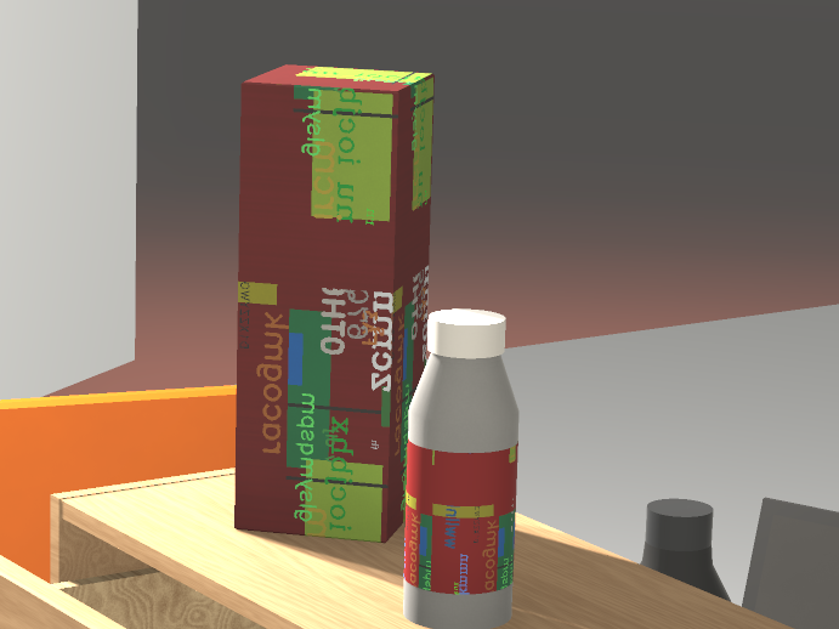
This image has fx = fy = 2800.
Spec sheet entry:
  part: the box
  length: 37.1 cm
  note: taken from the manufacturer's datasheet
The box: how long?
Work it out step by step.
Real span = 37.1 cm (your figure)
So the length is 37.1 cm.
